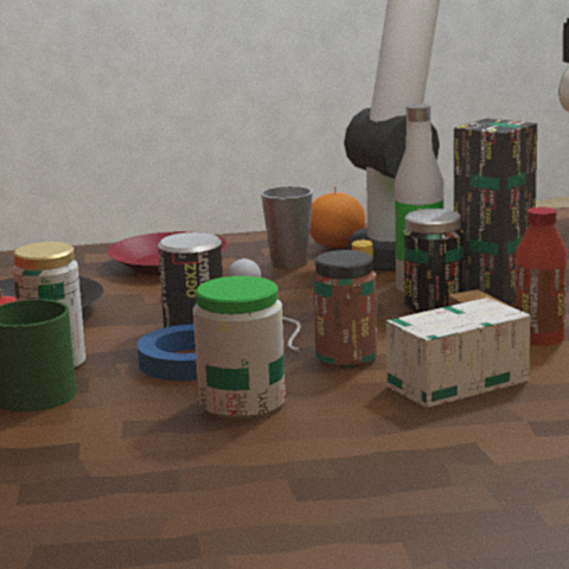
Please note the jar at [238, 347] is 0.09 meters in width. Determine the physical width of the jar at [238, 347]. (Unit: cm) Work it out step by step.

Physical size = 9.0 cm (from the question)
So the width is 9.0 cm.
